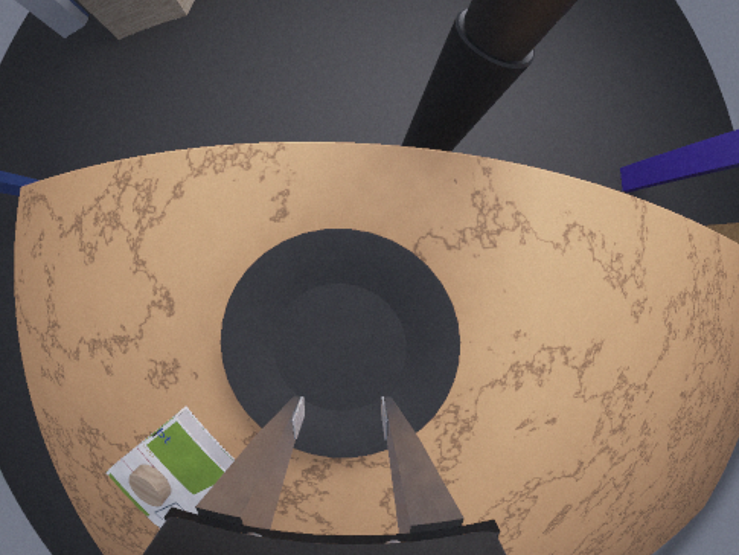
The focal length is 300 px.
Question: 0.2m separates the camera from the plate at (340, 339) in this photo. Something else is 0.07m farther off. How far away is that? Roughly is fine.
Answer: 0.27m

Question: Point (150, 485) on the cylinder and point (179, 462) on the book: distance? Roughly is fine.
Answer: 0.04m

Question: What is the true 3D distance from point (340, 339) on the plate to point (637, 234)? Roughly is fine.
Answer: 0.31m

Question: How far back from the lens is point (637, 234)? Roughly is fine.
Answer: 0.22m

